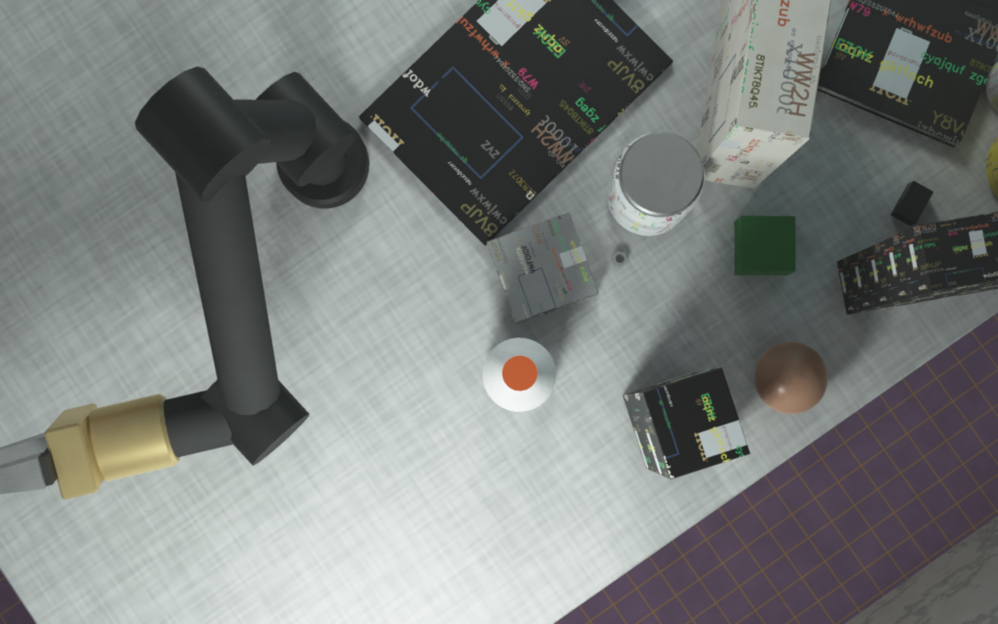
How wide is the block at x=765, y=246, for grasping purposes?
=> 5.5 centimeters
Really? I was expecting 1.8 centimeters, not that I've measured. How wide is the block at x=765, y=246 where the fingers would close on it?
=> 5.5 centimeters
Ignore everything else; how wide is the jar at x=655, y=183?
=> 7.6 centimeters
